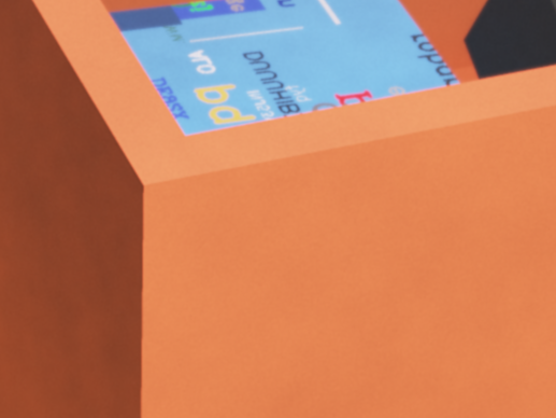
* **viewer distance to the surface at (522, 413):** 73 centimetres
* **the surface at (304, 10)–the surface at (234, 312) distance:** 24 centimetres
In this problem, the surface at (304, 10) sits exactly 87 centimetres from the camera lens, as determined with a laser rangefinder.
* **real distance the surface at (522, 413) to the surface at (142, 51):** 19 centimetres
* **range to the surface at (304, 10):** 87 centimetres
